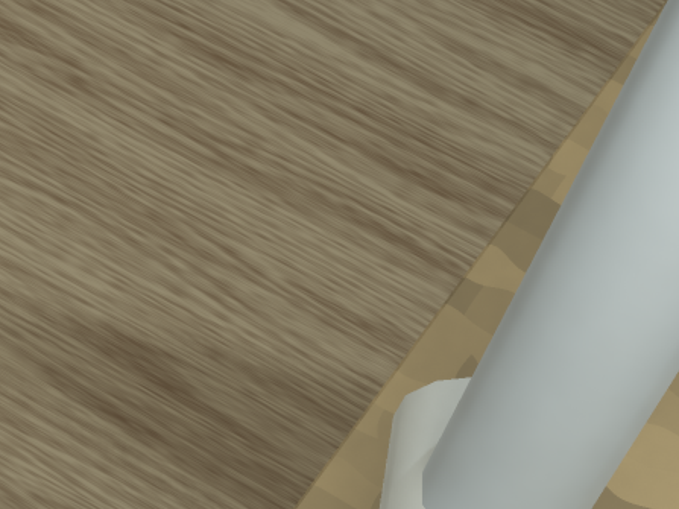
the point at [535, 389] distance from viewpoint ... 122.9cm
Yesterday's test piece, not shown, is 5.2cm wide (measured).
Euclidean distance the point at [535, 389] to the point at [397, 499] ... 15.9cm
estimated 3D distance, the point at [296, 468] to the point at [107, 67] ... 42.9cm
